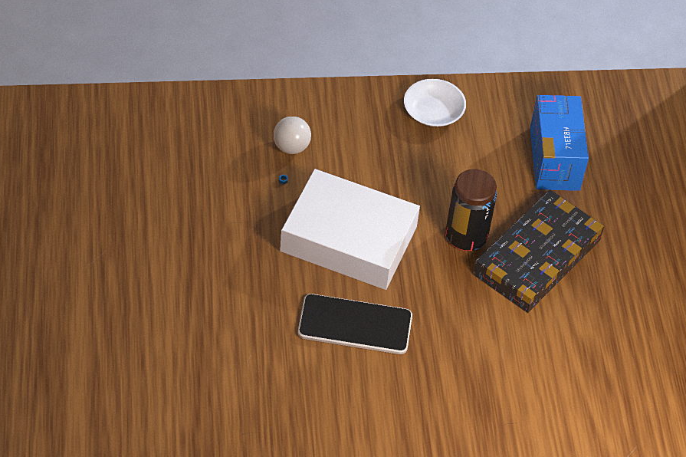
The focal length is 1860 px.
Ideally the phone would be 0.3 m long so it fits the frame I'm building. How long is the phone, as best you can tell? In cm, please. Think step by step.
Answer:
Depth ≈ 260.5 cm
Edge pixels: (301, 315), (409, 332)
Size in pixels = sqrt((409 - 301)^2 + (332 - 315)^2) = 109 px
True size = depth * size in pixels / focal length = 260.5 * 109 / 1860 = 15.3 cm
